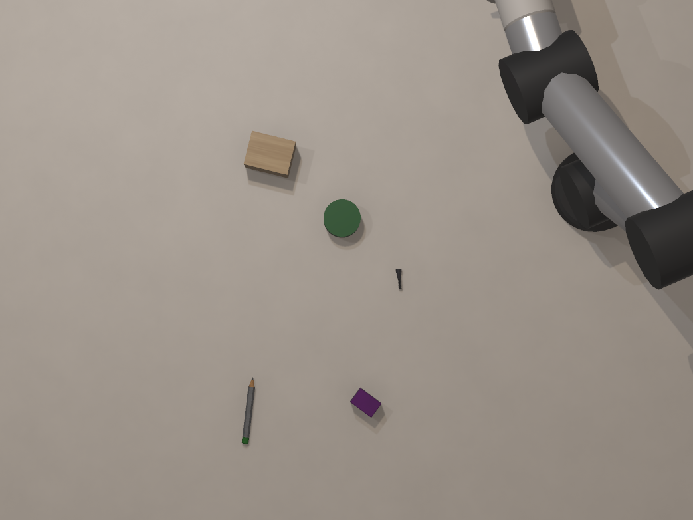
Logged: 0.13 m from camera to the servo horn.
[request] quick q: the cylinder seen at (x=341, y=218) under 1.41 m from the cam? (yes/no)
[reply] no
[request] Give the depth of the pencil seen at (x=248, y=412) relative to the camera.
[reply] Somewhere near 1.7 m.
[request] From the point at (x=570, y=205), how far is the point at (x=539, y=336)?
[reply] It comes to 0.18 m.
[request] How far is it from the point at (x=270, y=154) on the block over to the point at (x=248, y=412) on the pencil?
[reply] About 0.34 m apart.
